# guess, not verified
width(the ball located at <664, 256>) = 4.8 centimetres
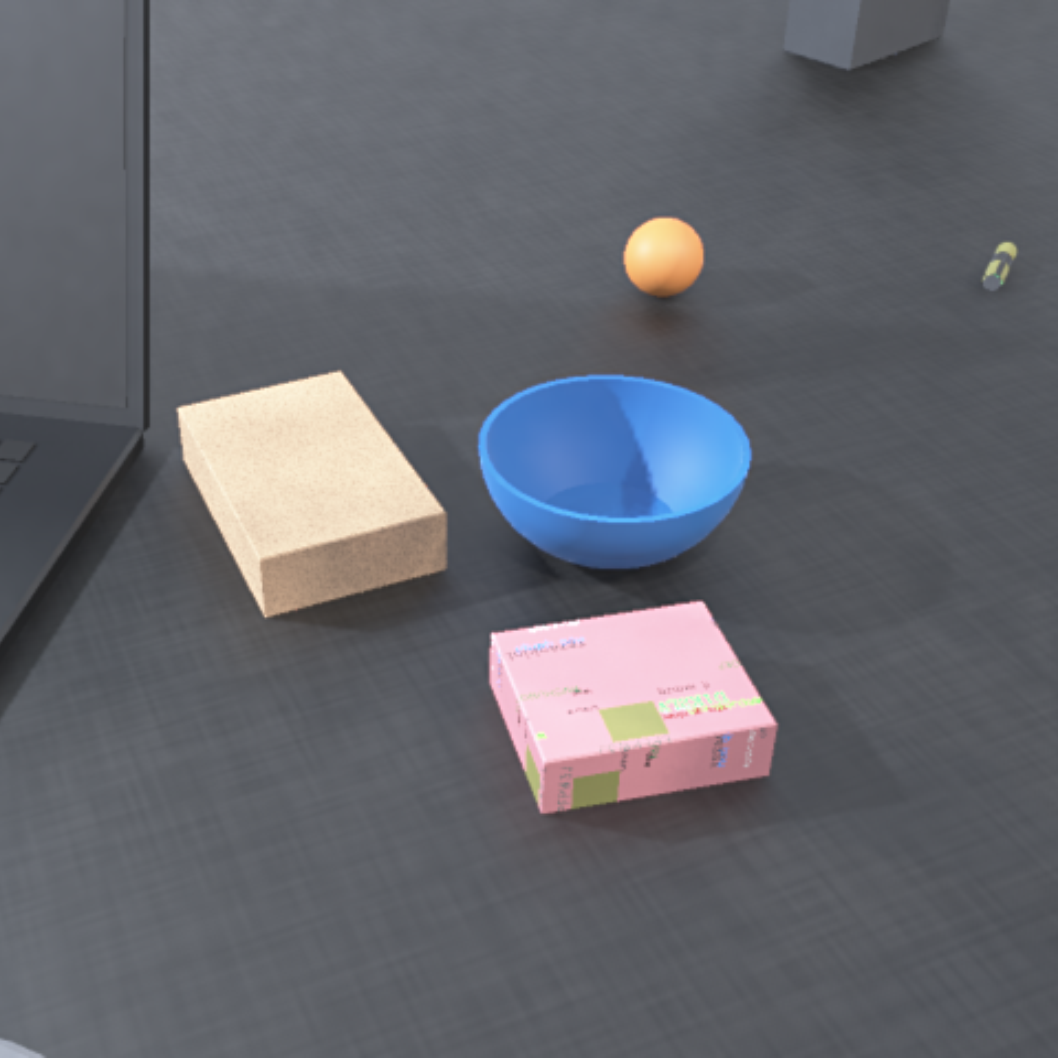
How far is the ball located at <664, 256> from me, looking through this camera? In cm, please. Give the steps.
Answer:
Actual size ≈ 4.0 cm
Edge pixels: (627, 256), (702, 256)
Apparent size = 702 - 627 = 75 px
Focal length ≈ 1470 px
Depth = focal length × actual size / apparent size = 1470 × 4.0 / 75 = 78.4 cm
